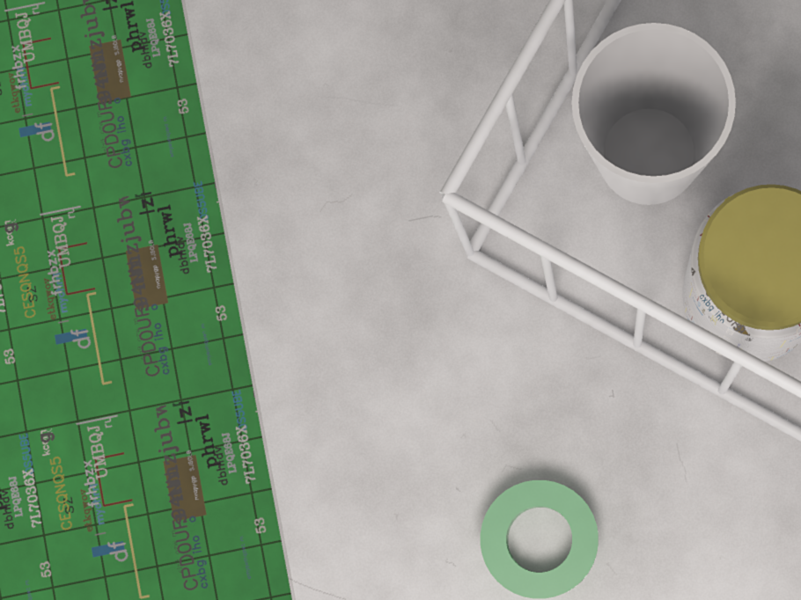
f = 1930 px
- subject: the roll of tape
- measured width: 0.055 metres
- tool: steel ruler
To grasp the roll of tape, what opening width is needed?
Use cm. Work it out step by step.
Real size = 5.5 cm (from the question)
No estimate is needed, so the answer is 5.5 cm.
